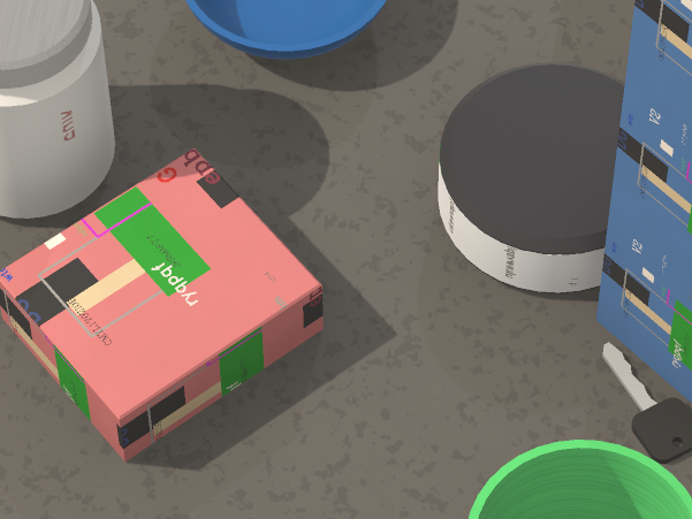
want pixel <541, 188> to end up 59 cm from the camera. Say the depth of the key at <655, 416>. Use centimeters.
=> 107.2 cm
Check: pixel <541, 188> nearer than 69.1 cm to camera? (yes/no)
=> no
